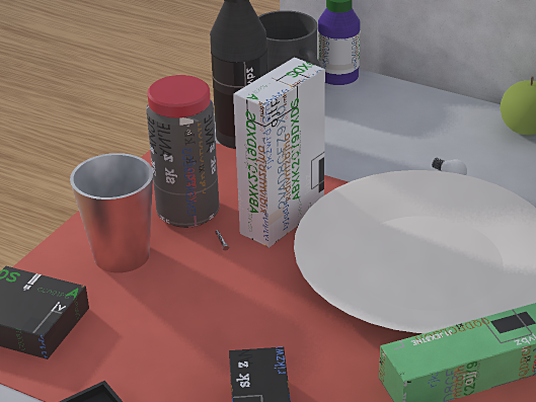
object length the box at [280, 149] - 17 cm
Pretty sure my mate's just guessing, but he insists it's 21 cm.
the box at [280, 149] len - 17 cm
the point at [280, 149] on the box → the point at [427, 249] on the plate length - 17.6 cm
